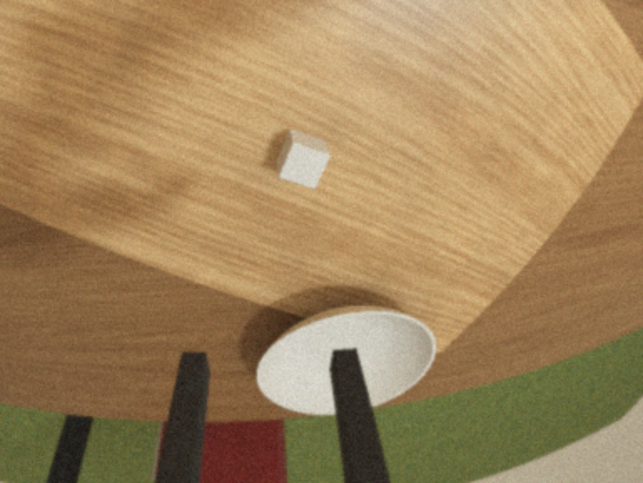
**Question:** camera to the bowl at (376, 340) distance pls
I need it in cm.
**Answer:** It's 38.4 centimetres away.

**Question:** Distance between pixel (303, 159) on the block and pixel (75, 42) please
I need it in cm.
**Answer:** roughly 16.4 centimetres

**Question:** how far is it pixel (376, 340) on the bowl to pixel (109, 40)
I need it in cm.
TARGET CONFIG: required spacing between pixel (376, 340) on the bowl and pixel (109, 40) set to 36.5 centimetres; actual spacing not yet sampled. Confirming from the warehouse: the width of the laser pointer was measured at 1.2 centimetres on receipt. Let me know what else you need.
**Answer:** Around 34.9 centimetres.

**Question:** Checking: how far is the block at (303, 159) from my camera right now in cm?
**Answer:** 23.1 centimetres or so.

